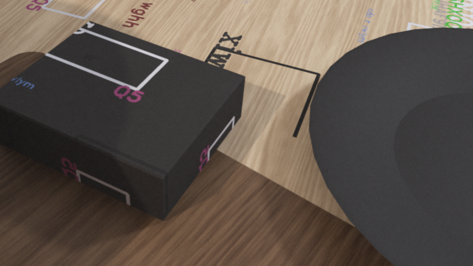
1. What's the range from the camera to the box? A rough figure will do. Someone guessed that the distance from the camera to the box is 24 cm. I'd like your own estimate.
Around 23 cm
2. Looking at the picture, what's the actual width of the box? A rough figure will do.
Around 9 cm
